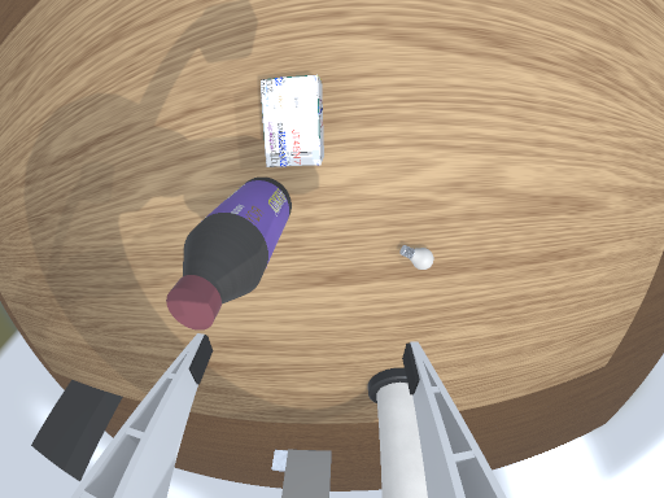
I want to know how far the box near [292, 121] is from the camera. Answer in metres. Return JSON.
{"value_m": 0.209}
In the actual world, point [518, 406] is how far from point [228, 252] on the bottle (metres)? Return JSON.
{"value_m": 2.902}
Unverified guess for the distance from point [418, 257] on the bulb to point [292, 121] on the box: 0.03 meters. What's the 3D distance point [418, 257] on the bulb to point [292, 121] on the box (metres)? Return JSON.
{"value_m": 0.184}
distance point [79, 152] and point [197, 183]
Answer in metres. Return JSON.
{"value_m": 0.201}
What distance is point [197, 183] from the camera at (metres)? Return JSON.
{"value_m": 0.281}
